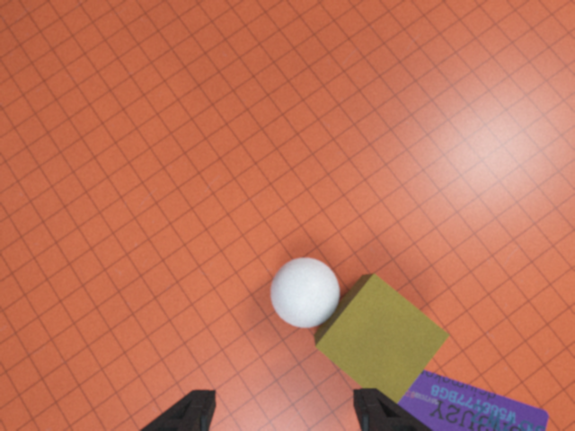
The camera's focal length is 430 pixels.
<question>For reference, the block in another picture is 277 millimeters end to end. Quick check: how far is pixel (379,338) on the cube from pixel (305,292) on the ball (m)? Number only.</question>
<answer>0.045</answer>
